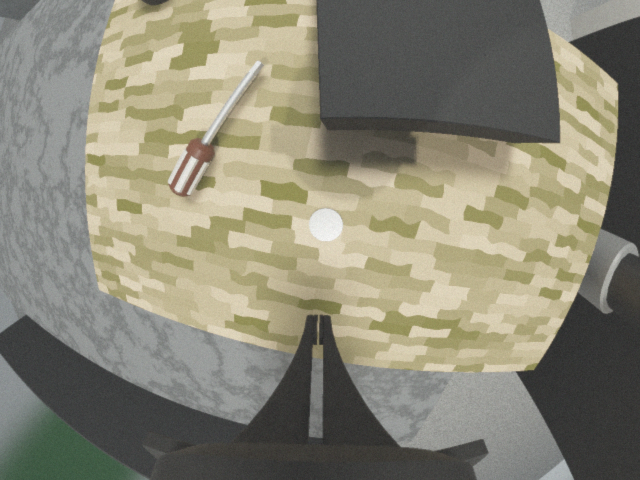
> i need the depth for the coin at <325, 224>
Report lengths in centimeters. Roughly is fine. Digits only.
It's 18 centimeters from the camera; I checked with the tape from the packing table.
18
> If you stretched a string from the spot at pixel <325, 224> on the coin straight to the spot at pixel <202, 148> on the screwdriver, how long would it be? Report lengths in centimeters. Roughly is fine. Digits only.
10
